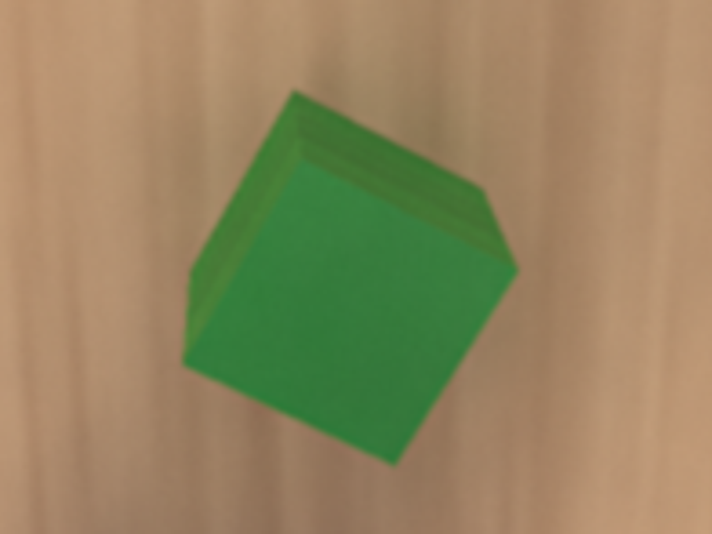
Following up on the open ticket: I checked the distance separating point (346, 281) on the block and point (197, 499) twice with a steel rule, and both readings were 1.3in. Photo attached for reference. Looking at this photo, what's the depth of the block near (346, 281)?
4.1in
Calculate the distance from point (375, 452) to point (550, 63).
1.3in
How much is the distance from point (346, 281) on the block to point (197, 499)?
1.3in
